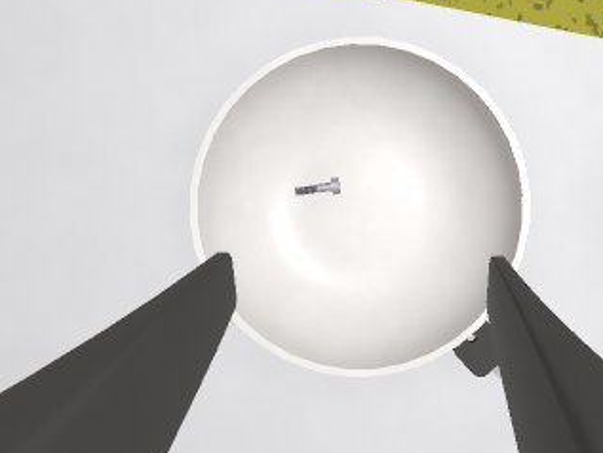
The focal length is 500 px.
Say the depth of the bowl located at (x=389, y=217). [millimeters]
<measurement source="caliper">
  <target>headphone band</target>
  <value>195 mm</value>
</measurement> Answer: 231 mm from the camera.
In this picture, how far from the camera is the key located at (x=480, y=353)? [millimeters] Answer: The camera is 229 mm from the key located at (x=480, y=353).
